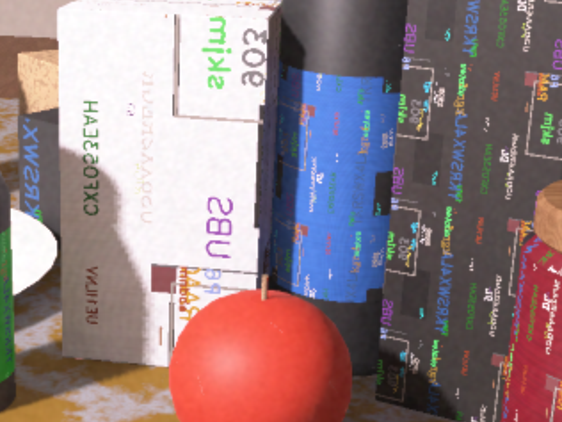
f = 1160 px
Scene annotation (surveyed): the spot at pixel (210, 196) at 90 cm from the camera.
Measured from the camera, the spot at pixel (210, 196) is 90 cm away.
